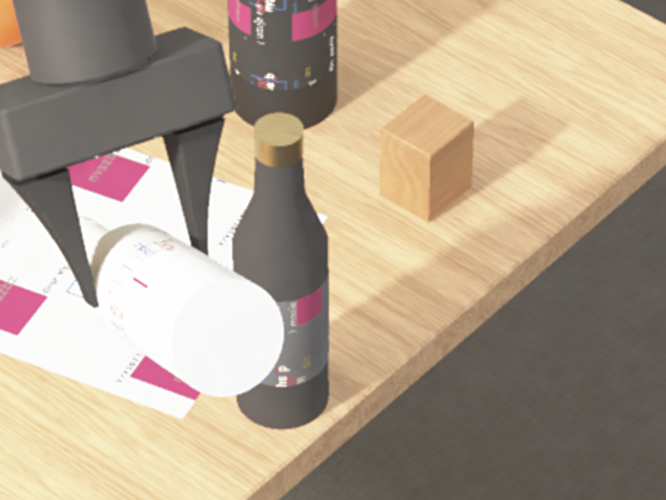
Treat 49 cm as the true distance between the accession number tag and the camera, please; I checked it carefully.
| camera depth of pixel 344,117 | 239 cm |
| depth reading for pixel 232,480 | 215 cm |
